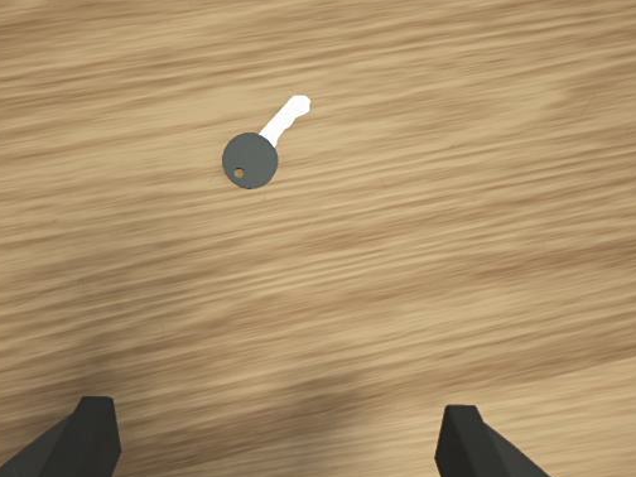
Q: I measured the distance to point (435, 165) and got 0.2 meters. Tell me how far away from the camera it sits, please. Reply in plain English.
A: From what you told me, 0.2 meters.
